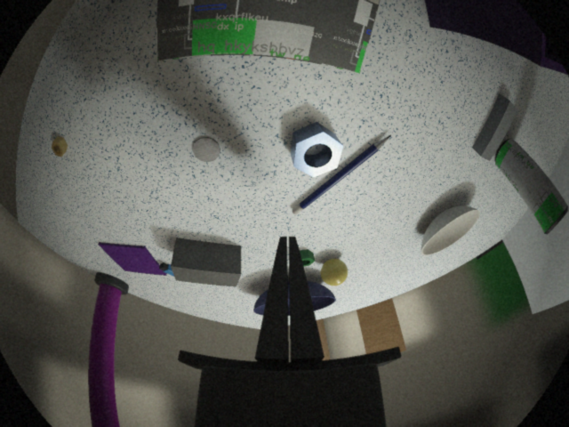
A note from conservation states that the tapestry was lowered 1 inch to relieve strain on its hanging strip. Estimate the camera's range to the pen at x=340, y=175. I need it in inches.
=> 6.2 inches.
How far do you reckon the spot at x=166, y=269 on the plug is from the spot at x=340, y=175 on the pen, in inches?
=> 10.5 inches.
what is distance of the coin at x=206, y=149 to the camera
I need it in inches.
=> 5.1 inches.
